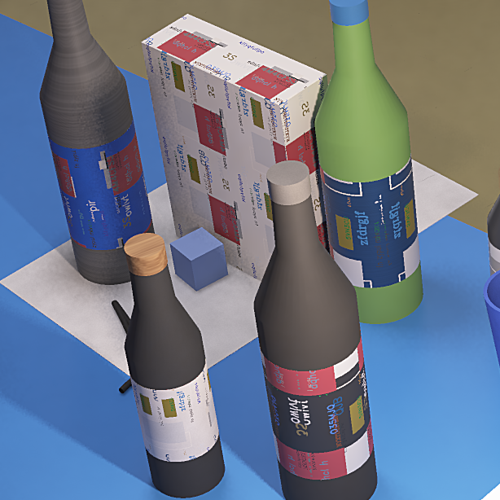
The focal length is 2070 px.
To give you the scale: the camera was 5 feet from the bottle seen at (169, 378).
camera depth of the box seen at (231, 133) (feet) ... 6
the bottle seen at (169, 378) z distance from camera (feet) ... 5
